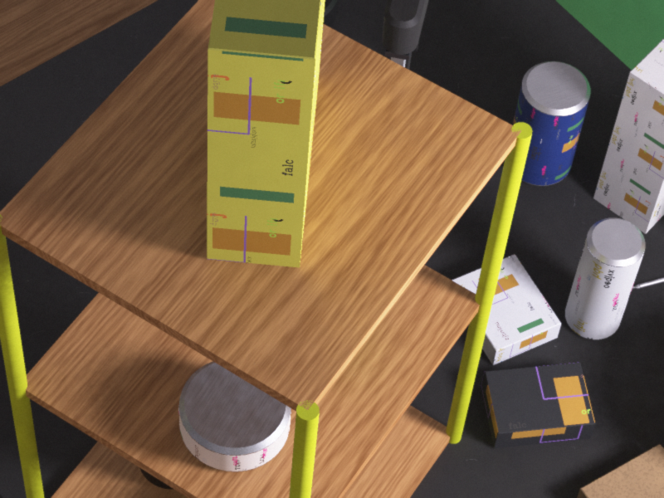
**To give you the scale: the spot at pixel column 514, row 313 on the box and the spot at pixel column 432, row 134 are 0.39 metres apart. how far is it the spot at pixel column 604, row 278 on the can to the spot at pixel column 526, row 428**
Straight line: 0.13 metres.

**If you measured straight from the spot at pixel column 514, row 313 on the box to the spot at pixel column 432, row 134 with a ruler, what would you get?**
I get 0.39 metres.

